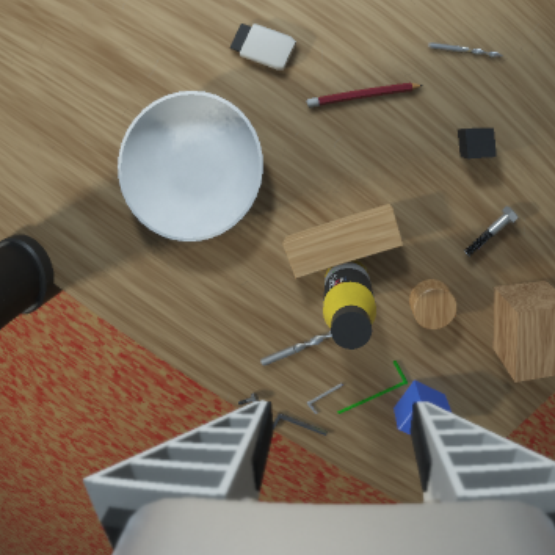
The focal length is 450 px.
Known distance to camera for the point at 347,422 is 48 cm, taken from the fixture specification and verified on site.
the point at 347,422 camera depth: 48 cm.
